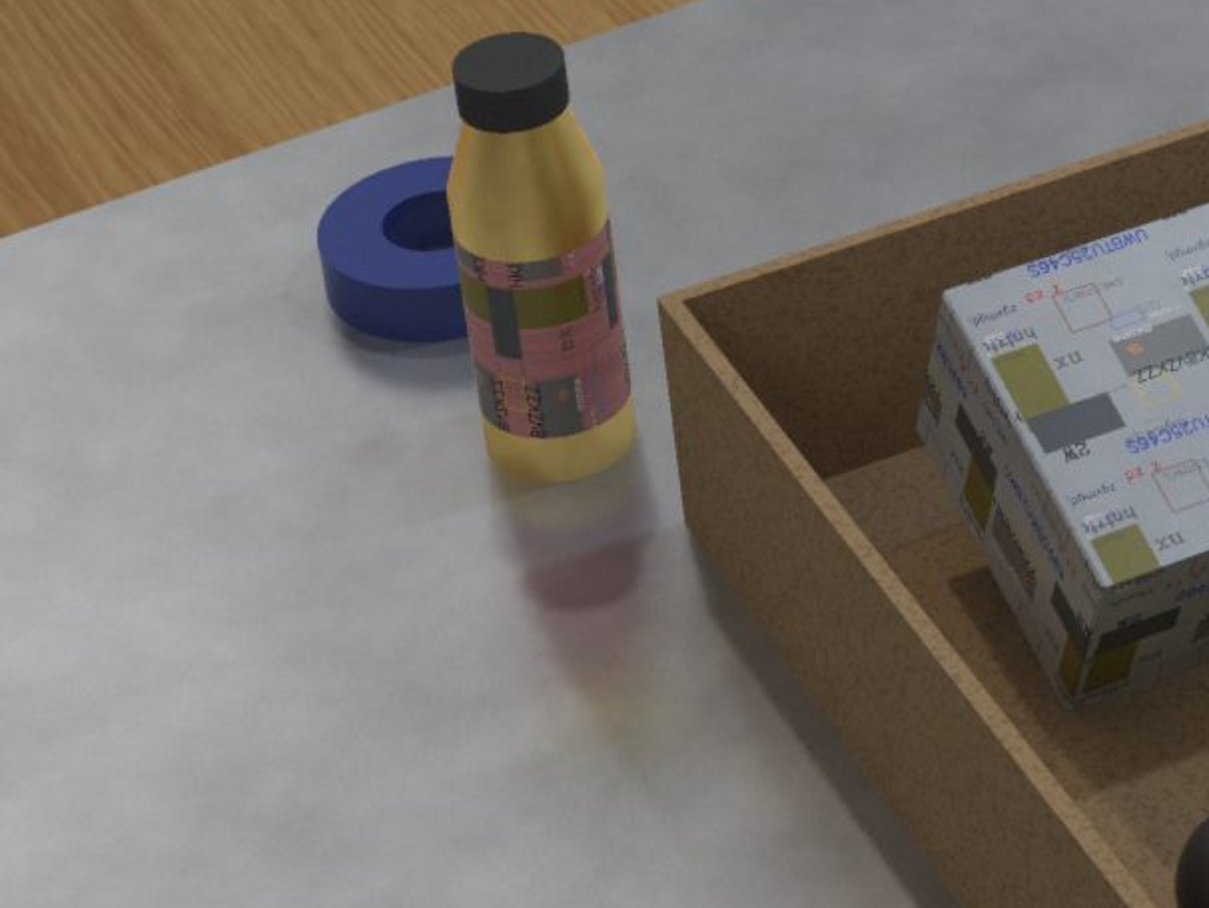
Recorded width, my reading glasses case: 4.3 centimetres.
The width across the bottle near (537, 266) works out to 4.1 centimetres.
